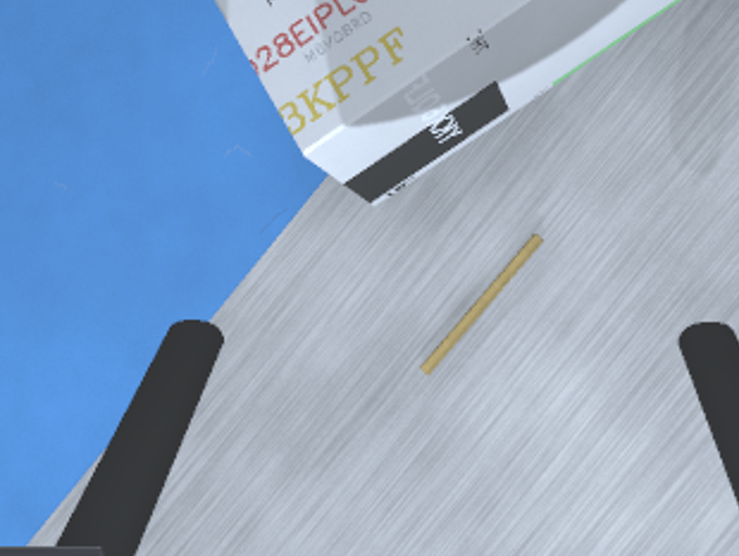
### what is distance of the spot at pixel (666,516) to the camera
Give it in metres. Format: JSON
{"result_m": 0.187}

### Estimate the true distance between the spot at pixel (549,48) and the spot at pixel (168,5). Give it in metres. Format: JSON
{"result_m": 0.138}

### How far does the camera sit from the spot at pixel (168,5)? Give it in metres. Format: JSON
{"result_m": 0.262}

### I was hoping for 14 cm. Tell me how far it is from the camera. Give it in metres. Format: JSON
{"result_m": 0.262}

